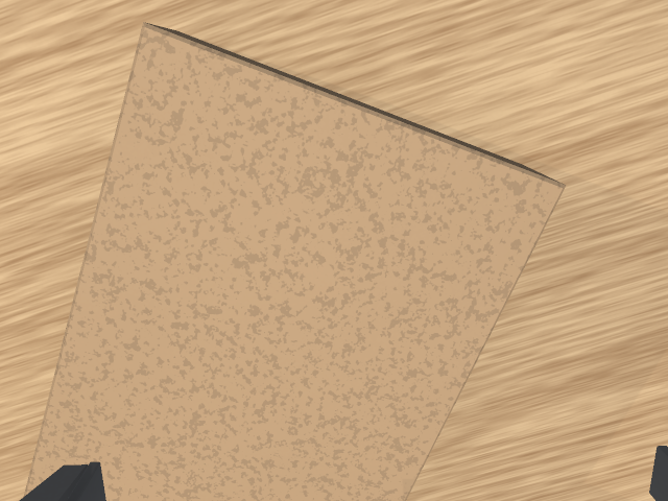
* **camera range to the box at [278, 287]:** 12.9cm
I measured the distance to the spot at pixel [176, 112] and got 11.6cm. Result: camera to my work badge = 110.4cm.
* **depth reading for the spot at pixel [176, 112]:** 11.6cm
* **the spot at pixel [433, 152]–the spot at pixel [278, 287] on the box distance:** 4.6cm
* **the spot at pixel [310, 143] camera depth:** 11.9cm
